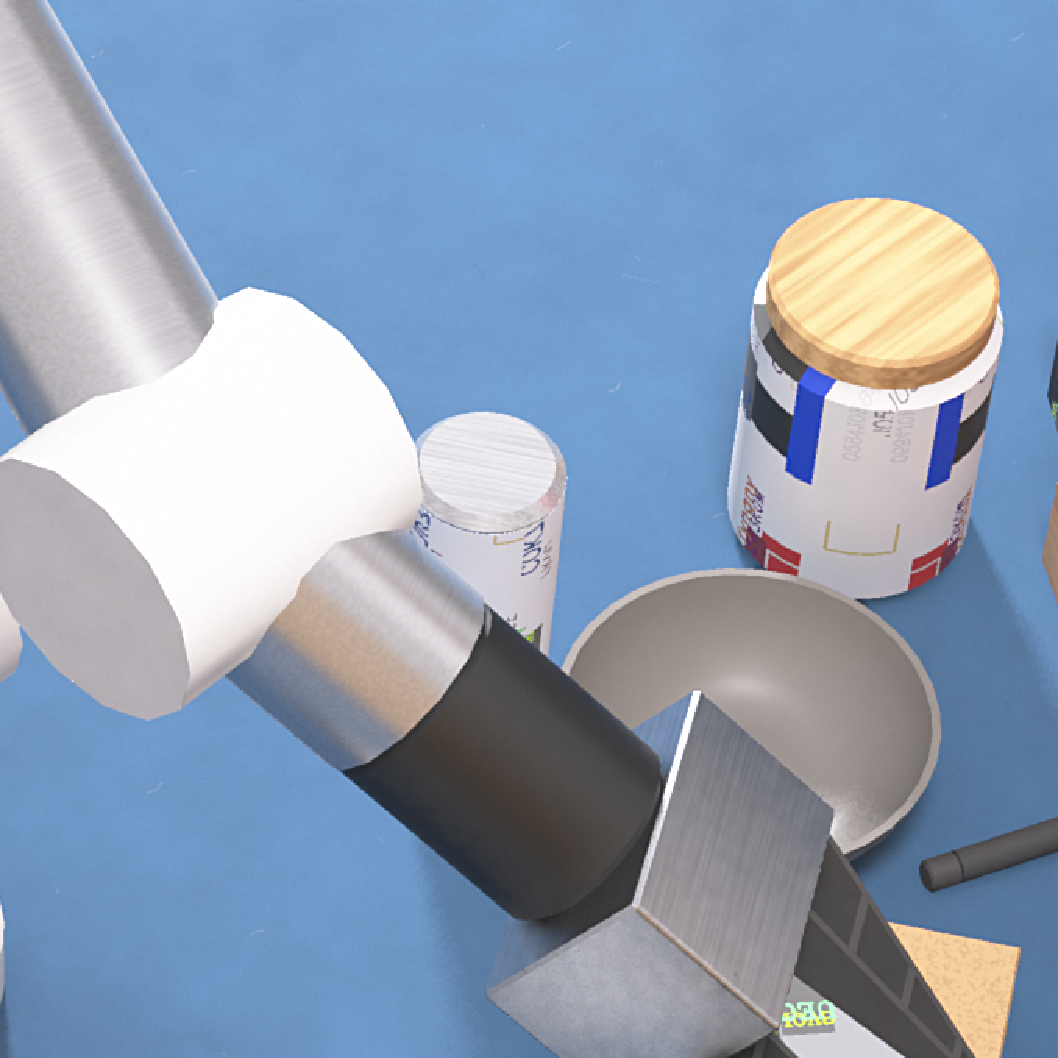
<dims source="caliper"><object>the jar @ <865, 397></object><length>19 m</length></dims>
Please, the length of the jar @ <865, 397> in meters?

It looks closer to 0.14 m, so I'd double-check that 19 m.

